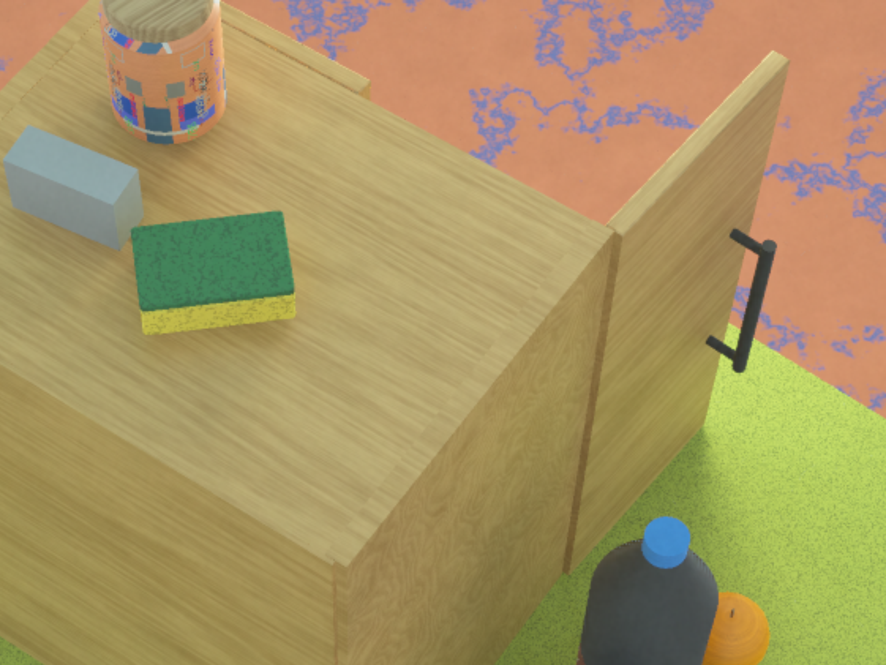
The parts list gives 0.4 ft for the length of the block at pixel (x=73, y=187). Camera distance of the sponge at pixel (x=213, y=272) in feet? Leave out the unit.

6.2

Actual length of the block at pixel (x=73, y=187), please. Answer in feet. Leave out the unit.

0.4

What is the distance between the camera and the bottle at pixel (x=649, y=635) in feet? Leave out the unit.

6.8

